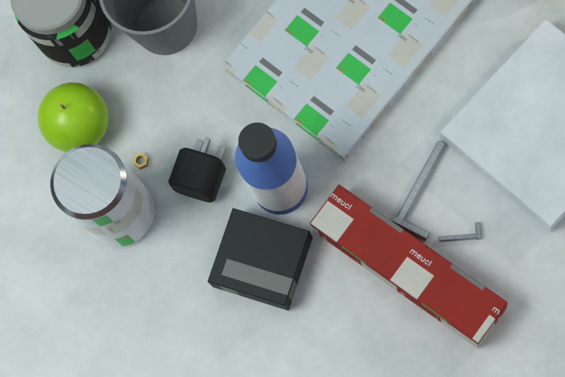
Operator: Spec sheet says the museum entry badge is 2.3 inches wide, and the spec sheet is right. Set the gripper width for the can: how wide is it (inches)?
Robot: 2.5
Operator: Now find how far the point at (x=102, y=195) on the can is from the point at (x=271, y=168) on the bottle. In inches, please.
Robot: 5.7
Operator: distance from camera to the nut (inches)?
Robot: 51
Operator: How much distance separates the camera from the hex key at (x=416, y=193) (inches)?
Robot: 49.2
